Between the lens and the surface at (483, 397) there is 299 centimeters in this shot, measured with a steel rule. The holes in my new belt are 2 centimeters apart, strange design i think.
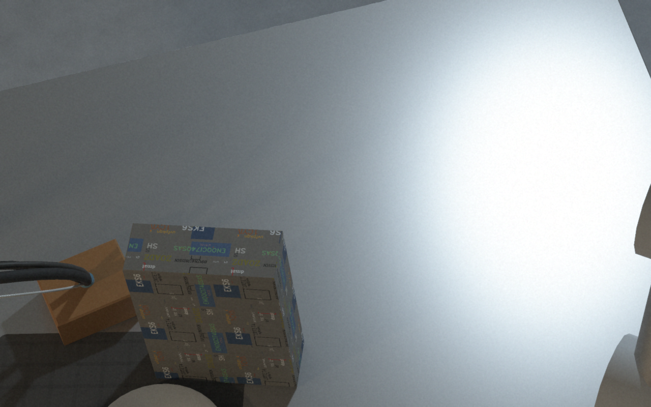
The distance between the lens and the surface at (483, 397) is 299 centimeters.
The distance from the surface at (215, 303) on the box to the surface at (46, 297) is 35 centimeters.
